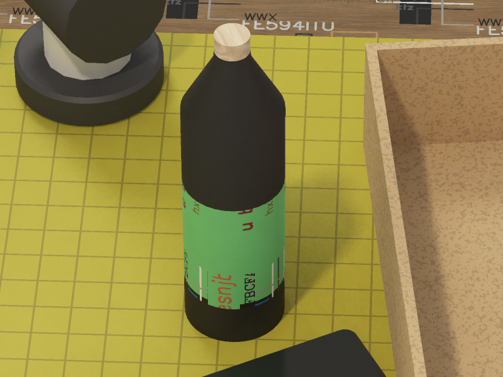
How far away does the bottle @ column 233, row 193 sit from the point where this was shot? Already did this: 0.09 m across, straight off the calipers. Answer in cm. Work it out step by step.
True span = 9.0 cm (from the question)
Edge pixels: (181, 182), (284, 182)
Apparent span = 284 − 181 = 103 px
Focal length ≈ 3380 px
Distance from the camera = focal length × true span ÷ apparent span = 3380 × 9.0 ÷ 103 = 295.3 cm
